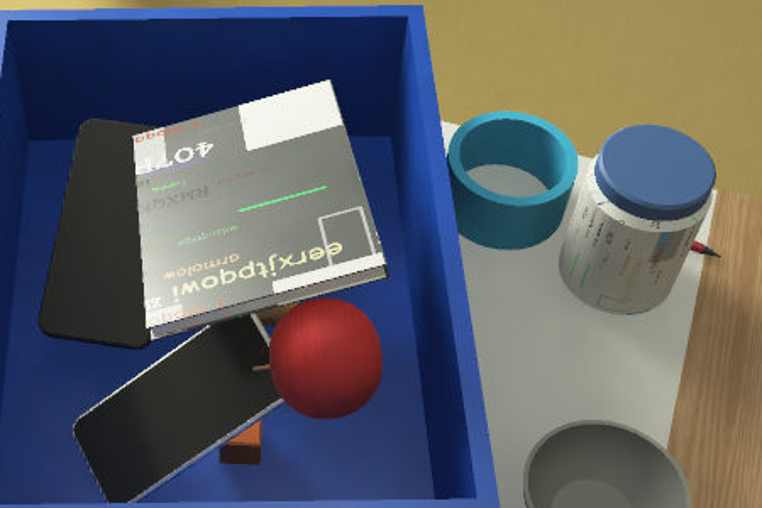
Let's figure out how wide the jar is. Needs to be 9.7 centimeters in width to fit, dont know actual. around 7.7 centimeters
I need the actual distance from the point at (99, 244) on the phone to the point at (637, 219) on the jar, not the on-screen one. around 34.8 centimeters
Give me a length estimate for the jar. around 12.9 centimeters
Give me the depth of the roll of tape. around 94.7 centimeters
